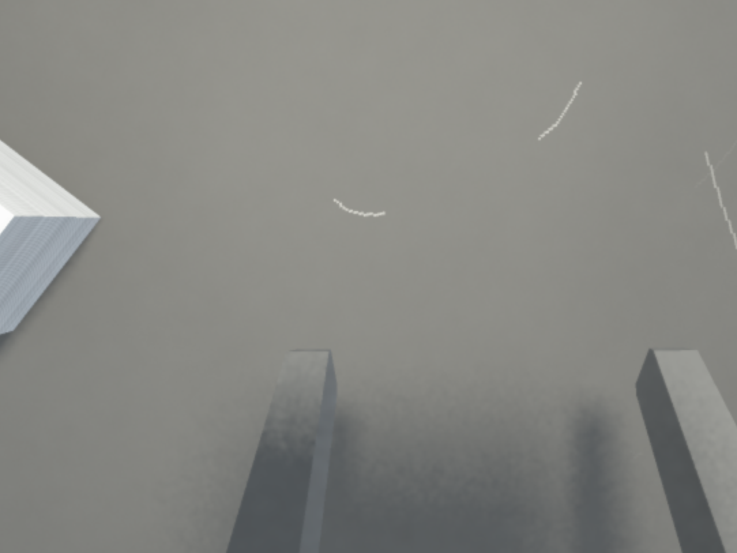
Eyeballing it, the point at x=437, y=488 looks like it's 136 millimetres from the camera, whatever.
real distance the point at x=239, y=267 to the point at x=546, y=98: 99 millimetres
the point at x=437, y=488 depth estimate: 179 millimetres
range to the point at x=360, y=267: 174 millimetres
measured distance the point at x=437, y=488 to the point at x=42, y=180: 139 millimetres
